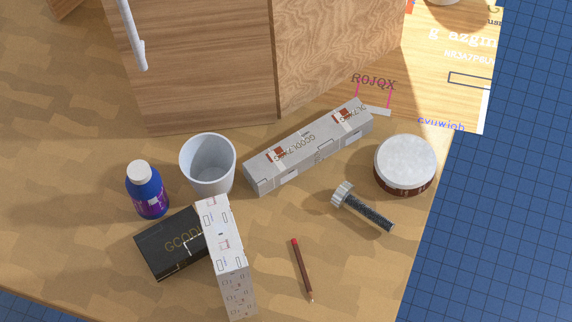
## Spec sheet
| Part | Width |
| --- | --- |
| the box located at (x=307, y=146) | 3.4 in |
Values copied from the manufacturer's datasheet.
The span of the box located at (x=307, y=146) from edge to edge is 3.4 in.
